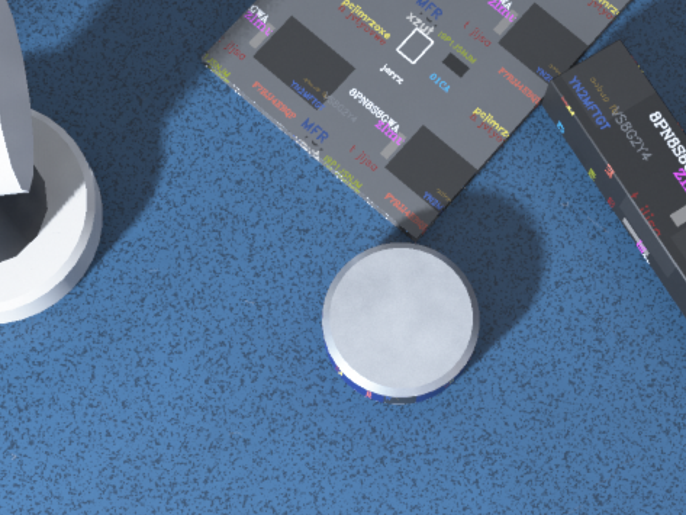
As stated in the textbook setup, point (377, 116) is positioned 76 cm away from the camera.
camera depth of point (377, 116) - 76 cm.
